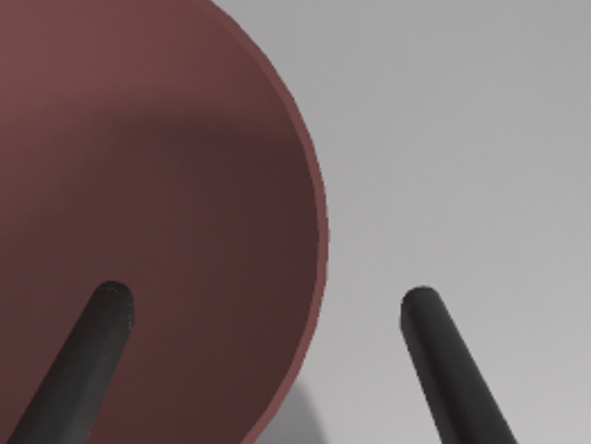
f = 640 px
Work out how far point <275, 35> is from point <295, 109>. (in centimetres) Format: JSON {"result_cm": 4.8}
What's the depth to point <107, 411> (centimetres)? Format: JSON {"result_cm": 17.2}
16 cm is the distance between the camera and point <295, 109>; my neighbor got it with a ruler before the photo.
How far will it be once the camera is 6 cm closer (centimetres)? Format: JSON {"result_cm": 10}
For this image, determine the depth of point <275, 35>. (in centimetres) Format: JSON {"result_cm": 19.7}
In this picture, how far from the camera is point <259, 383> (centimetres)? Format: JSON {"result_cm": 16.8}
